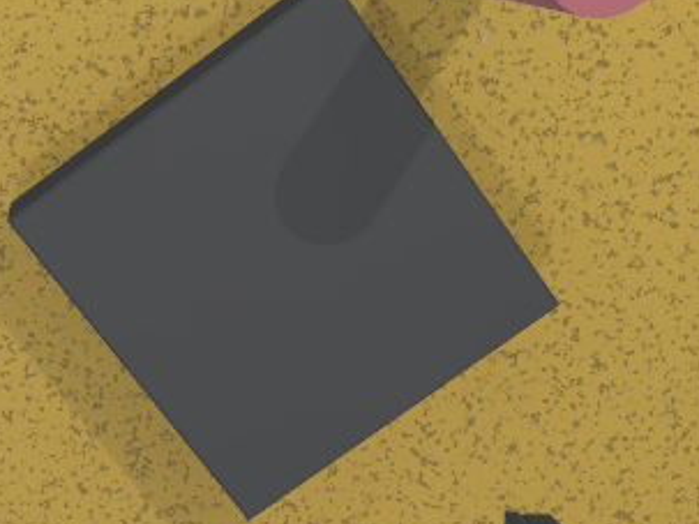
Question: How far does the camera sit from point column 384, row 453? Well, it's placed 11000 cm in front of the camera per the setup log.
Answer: It looks closer to 35.5 cm, so I'd double-check that 11000 cm.

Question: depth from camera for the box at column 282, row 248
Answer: Roughly 31.2 cm from the viewpoint.

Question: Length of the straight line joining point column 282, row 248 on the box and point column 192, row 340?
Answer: Around 3.1 cm, point to point.

